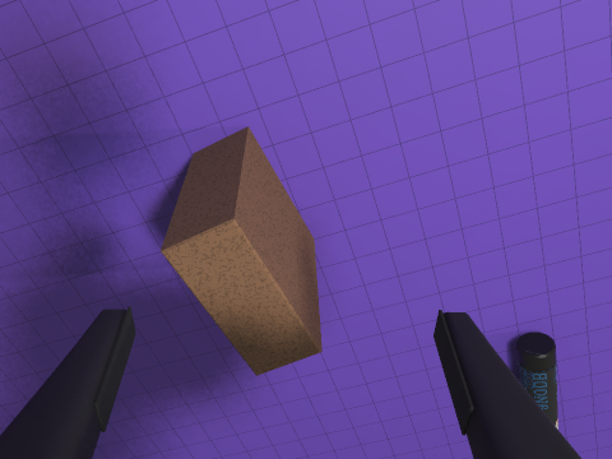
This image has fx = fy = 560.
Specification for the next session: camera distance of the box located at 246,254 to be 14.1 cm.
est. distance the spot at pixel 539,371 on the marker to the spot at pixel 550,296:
4.1 cm.
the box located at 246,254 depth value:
18.4 cm.
